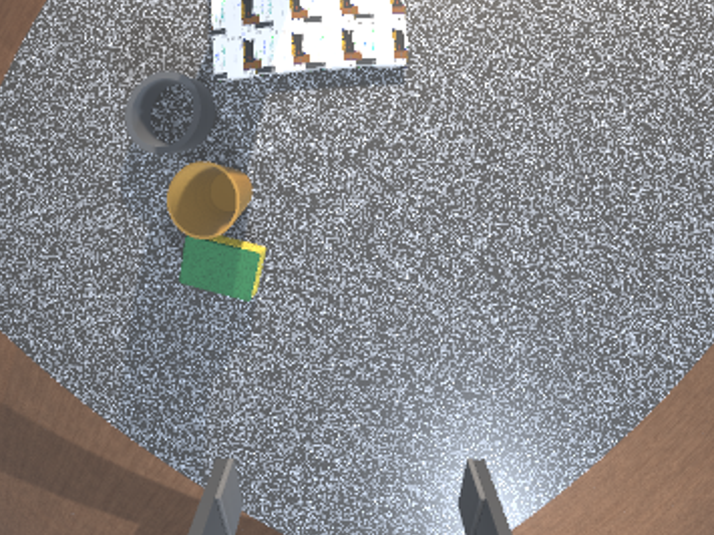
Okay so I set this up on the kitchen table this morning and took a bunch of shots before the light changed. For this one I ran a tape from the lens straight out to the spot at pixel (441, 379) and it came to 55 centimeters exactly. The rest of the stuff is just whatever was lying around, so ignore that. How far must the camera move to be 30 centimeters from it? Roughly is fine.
25 centimeters.
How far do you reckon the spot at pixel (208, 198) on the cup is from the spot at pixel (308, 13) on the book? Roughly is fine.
24 centimeters.
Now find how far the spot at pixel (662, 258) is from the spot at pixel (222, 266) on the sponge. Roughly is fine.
58 centimeters.
